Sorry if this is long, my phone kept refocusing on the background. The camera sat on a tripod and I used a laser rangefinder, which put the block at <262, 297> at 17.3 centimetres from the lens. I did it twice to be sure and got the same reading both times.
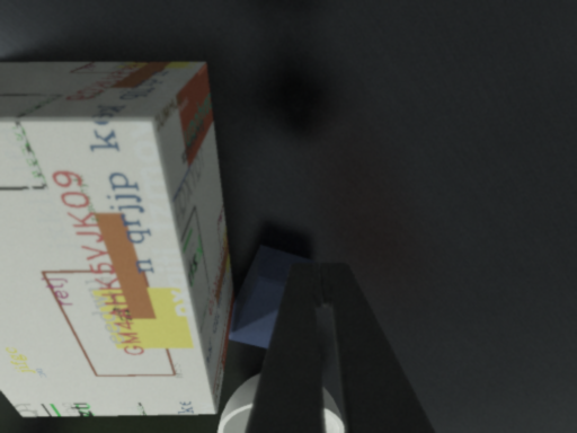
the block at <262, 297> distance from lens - 17.3 centimetres
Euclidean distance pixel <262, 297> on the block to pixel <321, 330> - 7.4 centimetres
